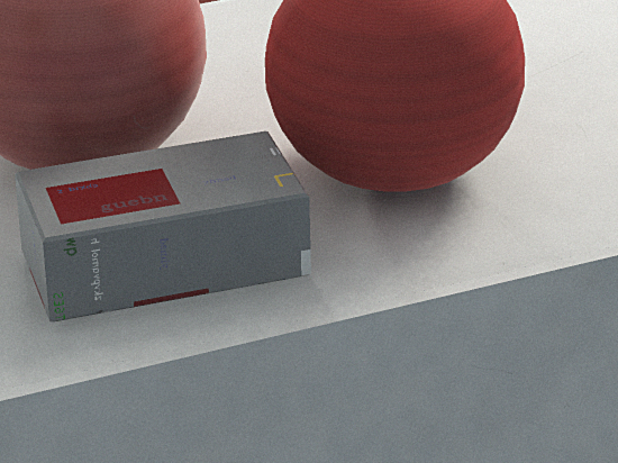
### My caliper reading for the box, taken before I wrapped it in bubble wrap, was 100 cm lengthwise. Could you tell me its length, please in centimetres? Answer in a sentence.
About 6.9 cm, going by the photo. Is 100 cm a typo?

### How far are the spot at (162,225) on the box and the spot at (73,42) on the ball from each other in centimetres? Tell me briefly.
5.3 cm

